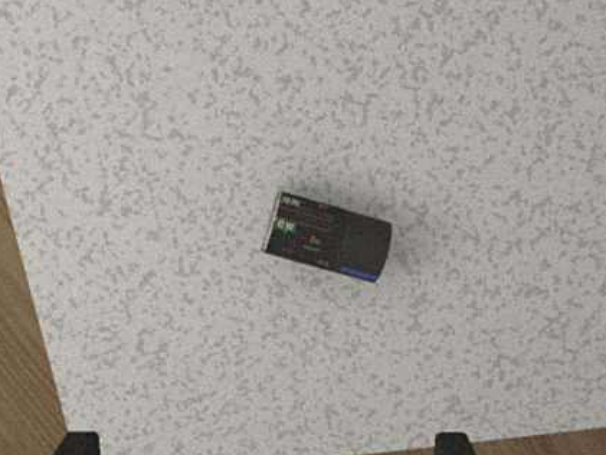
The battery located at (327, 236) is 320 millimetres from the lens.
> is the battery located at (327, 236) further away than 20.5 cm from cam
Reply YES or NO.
YES
